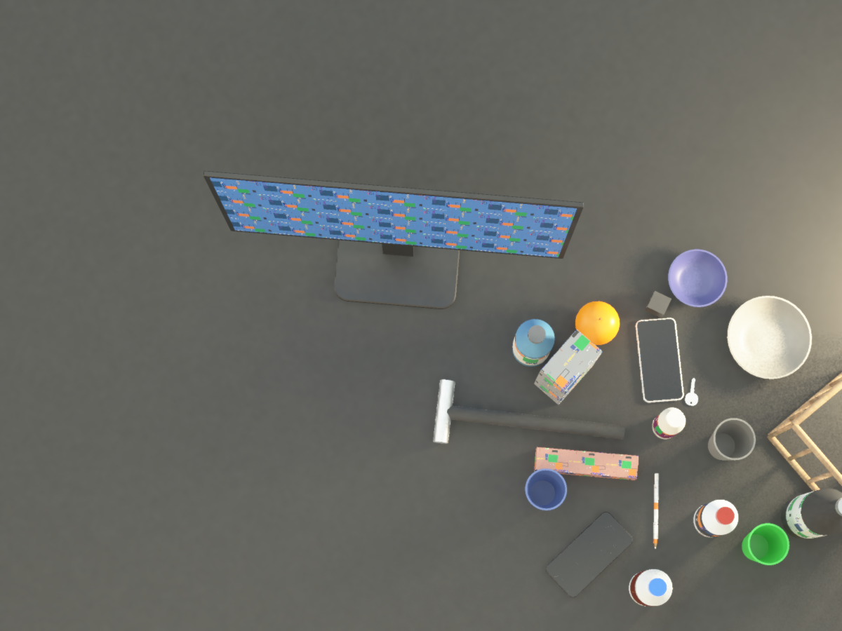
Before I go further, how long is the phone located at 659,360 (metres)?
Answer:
0.15
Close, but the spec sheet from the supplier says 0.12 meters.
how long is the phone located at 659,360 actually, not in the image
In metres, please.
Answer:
0.12
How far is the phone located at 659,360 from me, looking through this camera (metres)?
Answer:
2.3
